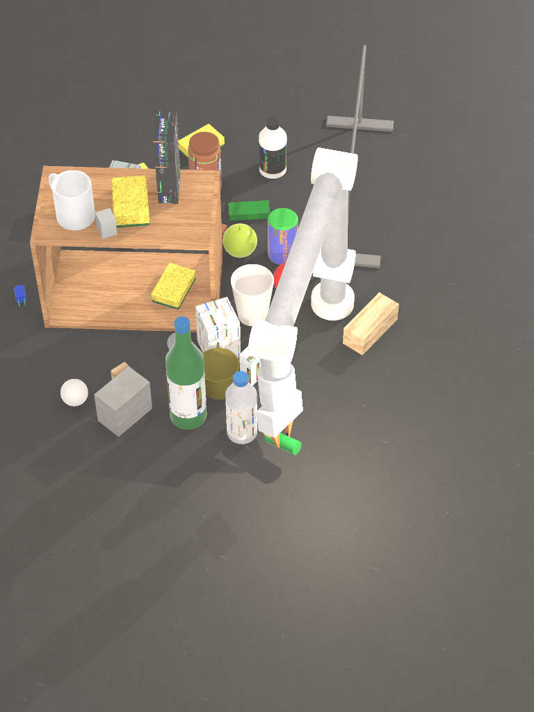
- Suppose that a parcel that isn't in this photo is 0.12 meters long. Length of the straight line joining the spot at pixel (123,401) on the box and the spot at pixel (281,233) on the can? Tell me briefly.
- Straight line: 0.55 meters.
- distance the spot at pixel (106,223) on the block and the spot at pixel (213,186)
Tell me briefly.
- ~0.26 meters
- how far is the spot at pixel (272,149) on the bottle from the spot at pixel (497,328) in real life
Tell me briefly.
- Roughly 0.67 meters in a straight line.
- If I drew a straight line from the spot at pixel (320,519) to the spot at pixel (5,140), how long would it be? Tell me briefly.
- It comes to 1.29 meters.
